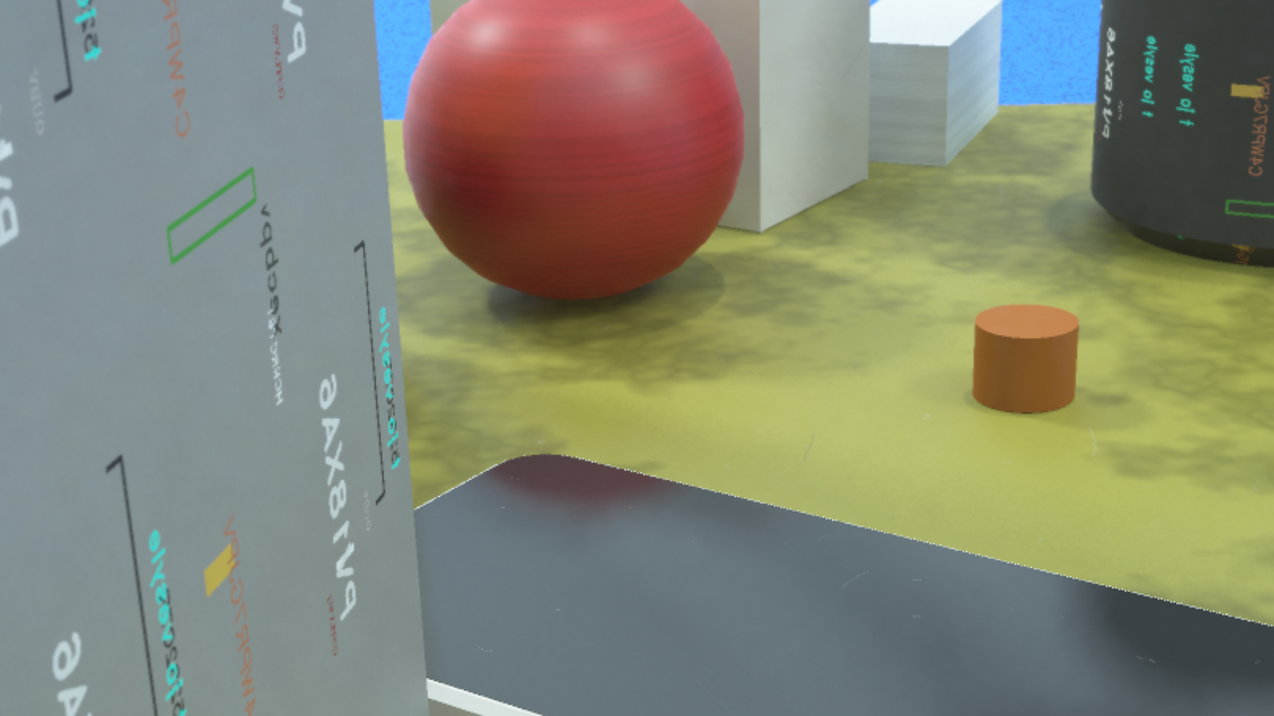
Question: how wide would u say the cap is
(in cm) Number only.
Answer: 1.8

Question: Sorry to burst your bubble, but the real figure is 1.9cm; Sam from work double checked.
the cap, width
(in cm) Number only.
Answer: 1.9

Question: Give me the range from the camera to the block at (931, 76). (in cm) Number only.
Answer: 57.3

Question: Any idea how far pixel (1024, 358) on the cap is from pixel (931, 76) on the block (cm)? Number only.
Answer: 17.2

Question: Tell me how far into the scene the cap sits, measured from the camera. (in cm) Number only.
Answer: 42.3

